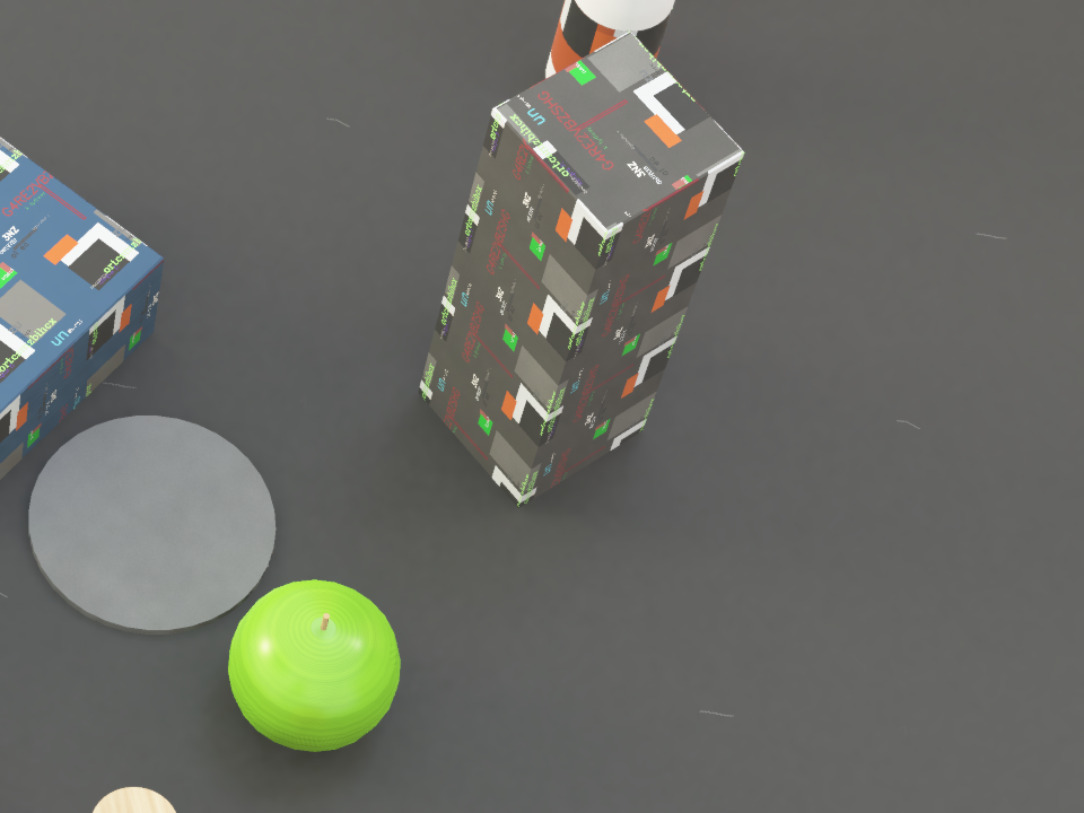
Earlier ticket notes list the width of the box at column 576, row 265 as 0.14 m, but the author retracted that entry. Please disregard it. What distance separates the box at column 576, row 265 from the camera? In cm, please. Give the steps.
Real size ≈ 10.2 cm
Endpoints: (461, 228), (685, 310)
Size in the image = √((685 − 461)² + (310 − 228)²) = 239 px
Focal length ≈ 3610 px
Depth = focal length × real size / size in the image = 3610 × 10.2 / 239 = 154.1 cm
